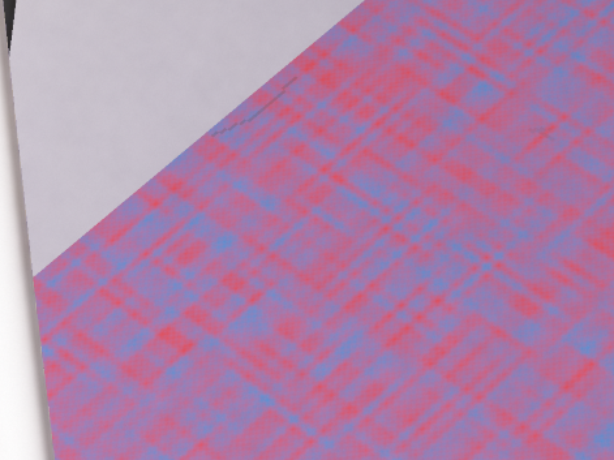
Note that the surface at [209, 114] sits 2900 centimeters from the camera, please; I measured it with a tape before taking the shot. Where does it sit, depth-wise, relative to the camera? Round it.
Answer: 2900 centimeters can't be right. It looks like about 60 centimeters.
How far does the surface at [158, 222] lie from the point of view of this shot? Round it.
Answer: 59 centimeters
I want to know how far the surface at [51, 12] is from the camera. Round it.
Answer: 56 centimeters
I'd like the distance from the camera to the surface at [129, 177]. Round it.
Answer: 59 centimeters
